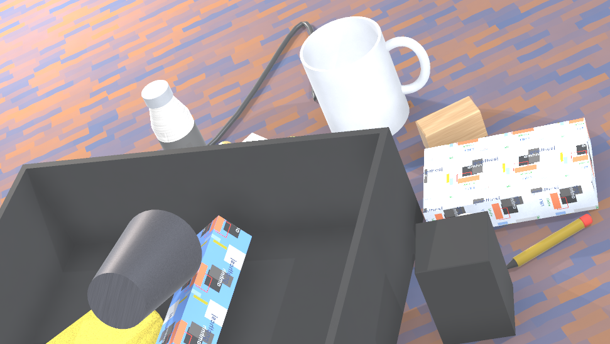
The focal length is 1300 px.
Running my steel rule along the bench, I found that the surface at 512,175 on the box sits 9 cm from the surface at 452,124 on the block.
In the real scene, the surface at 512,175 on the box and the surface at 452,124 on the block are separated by 9 cm, point to point.
